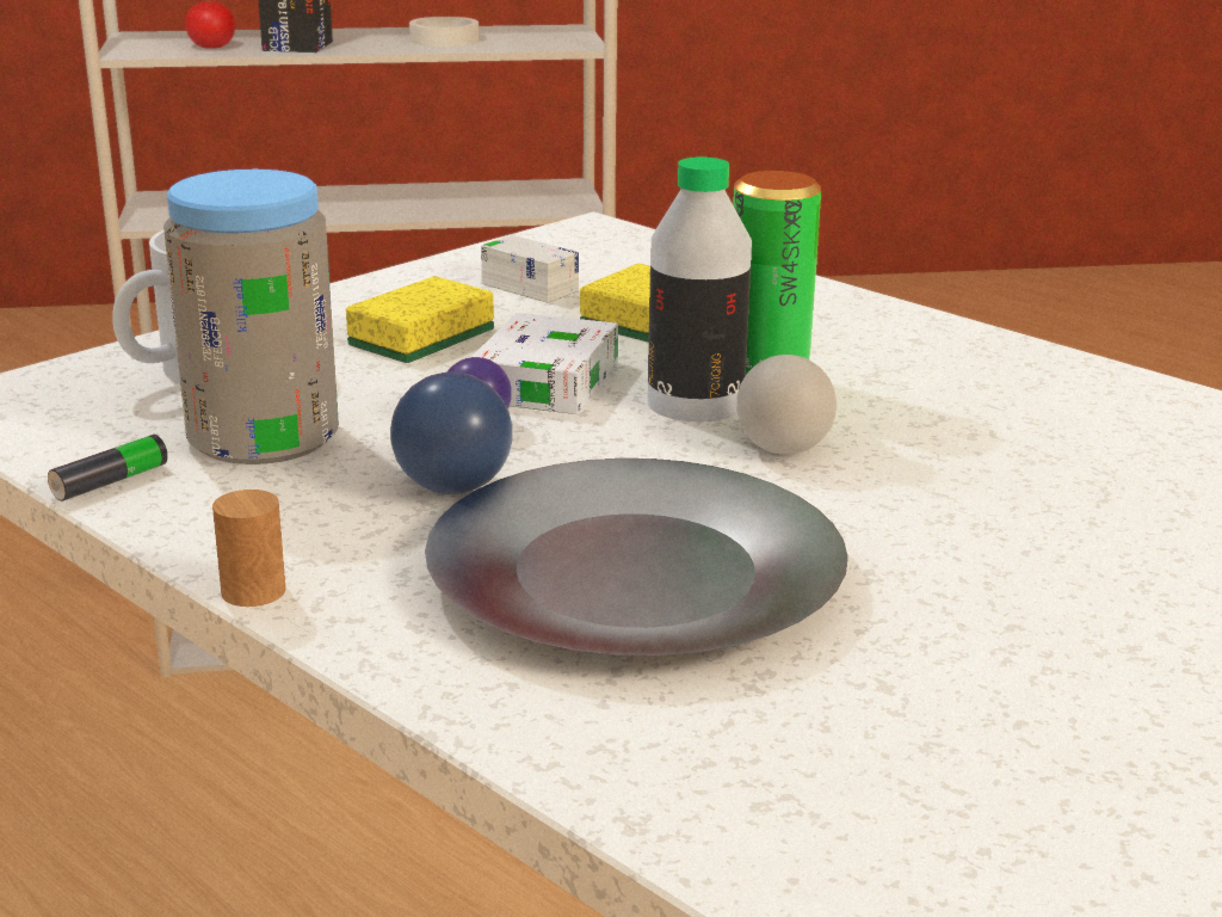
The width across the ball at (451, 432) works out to 2.6 inches.
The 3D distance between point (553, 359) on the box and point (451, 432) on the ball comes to 6.5 inches.
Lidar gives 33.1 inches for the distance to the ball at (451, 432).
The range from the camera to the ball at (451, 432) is 33.1 inches.
